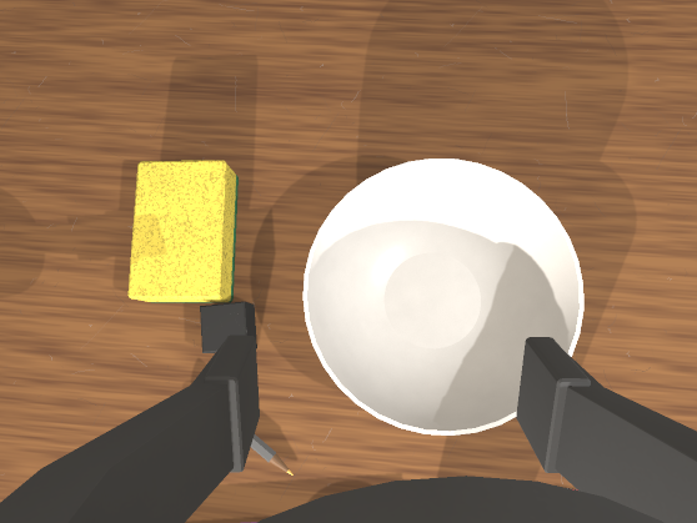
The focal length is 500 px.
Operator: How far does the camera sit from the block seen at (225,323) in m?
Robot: About 0.39 m
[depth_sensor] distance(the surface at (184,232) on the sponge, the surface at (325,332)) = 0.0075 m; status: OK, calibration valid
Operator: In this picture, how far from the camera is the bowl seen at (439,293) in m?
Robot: About 0.41 m
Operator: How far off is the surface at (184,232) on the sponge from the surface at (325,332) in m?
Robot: About 0.14 m, going by the photo. Is 0.0075 m a typo?
